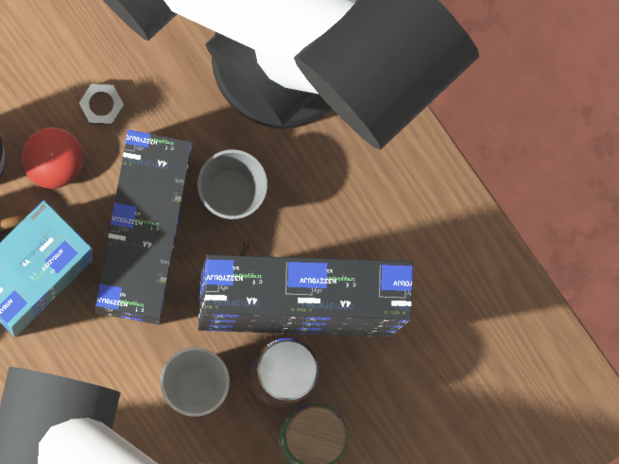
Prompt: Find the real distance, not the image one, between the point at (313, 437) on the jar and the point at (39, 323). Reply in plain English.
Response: Straight line: 1 foot.

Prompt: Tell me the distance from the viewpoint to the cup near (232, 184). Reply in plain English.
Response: About 14.3 feet.

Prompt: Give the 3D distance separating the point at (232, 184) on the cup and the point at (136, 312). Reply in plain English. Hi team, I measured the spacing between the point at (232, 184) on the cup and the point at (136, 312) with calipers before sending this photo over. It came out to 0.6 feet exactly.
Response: The answer is 0.6 feet.

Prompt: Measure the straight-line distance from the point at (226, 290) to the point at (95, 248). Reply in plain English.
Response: 1 foot

